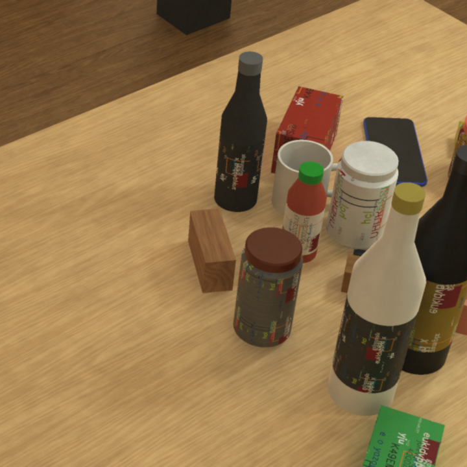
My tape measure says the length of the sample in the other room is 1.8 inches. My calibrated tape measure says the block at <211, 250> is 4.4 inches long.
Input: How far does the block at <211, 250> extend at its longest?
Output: 4.4 inches
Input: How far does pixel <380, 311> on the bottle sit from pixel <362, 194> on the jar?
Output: 11.2 inches
